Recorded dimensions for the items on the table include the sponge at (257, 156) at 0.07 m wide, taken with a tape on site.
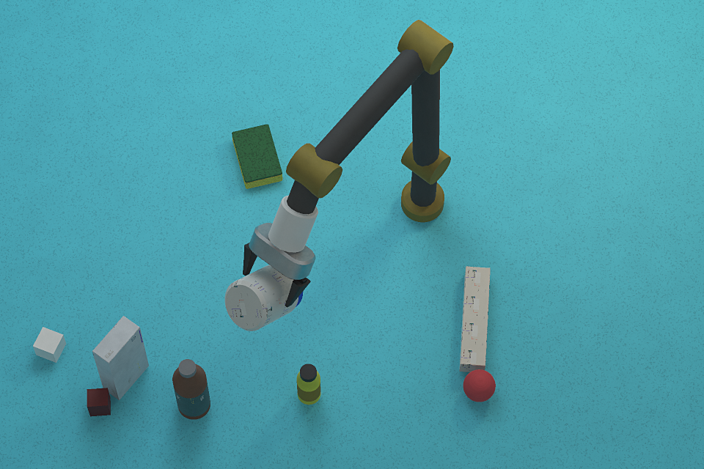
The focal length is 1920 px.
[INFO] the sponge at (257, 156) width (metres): 0.07
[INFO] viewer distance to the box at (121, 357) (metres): 3.16
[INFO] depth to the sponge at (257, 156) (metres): 3.45
